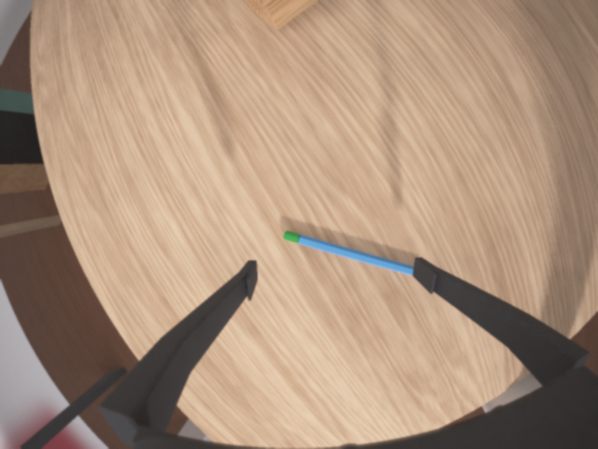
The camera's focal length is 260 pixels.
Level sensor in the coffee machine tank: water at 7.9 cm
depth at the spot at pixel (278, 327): 20.9 cm
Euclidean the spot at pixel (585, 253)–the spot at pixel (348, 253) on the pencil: 26.1 cm
